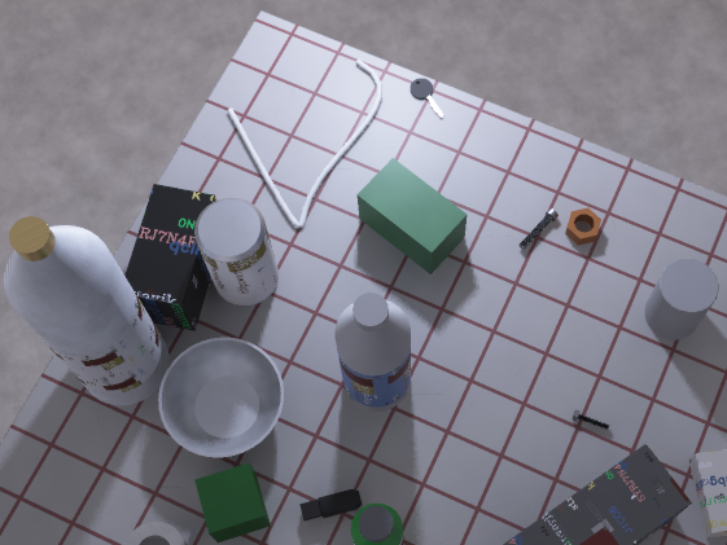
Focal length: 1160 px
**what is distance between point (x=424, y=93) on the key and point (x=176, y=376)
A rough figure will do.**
Roughly 16 inches

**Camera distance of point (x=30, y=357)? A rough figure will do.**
Roughly 83 inches

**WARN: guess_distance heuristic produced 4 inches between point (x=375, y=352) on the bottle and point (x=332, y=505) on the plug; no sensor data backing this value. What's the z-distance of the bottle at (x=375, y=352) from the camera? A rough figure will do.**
Roughly 40 inches

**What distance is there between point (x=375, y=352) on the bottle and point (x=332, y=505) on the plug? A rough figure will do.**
Roughly 7 inches

